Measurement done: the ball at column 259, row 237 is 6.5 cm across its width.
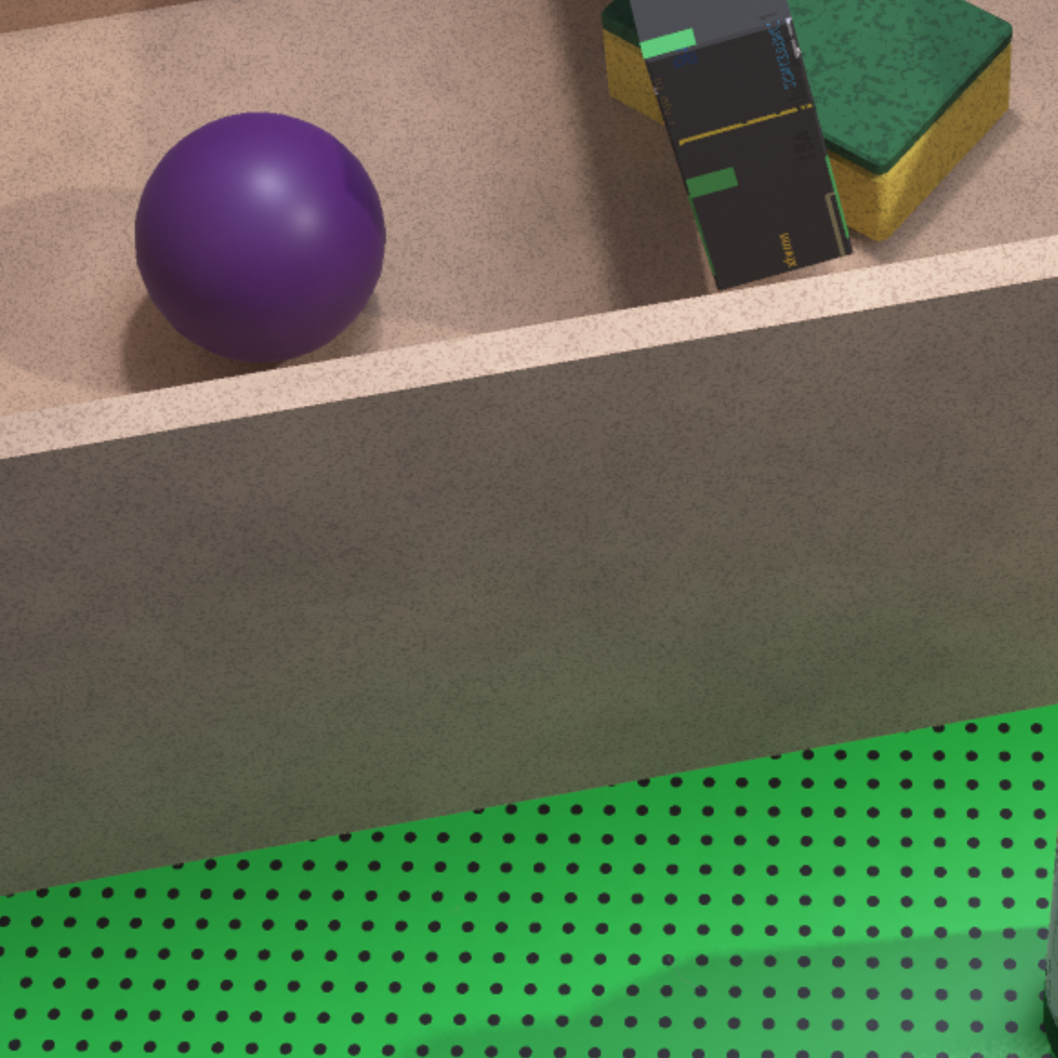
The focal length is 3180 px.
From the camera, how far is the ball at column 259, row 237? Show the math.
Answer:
Actual size = 6.5 cm (from the question)
Opposite edges: (171, 148), (348, 325)
Size in pixels = √((348 − 171)² + (325 − 148)²) = 250 px
Depth = focal length × actual size ÷ size in pixels = 3180 × 6.5 ÷ 250 = 82.7 cm
